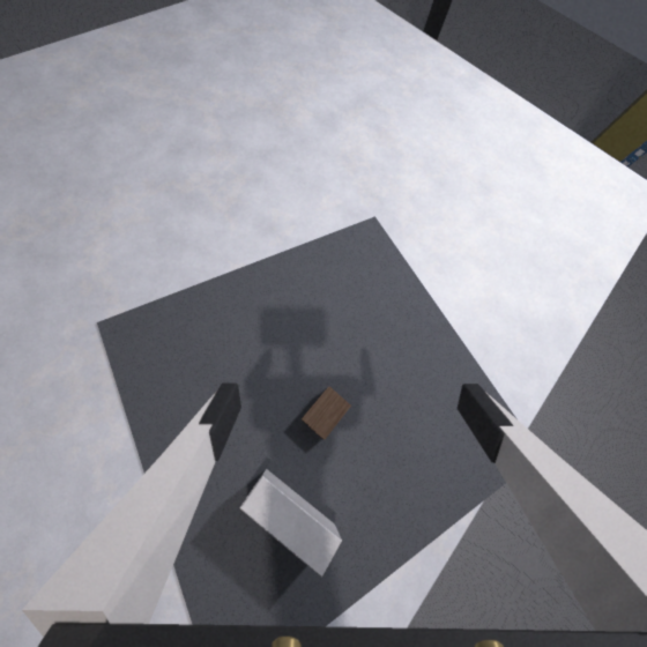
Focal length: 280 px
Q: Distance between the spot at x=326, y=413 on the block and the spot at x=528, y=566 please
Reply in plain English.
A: It's about 1.41 meters.
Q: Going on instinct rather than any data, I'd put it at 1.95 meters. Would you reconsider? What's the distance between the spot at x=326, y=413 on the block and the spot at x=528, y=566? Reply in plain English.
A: That's roughly 1.41 meters.
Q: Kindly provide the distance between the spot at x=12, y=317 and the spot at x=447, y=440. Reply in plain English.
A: Just about 0.56 meters.
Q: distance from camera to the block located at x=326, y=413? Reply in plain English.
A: Approximately 0.32 meters.
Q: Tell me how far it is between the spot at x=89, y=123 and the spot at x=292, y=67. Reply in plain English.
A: It comes to 0.4 meters.
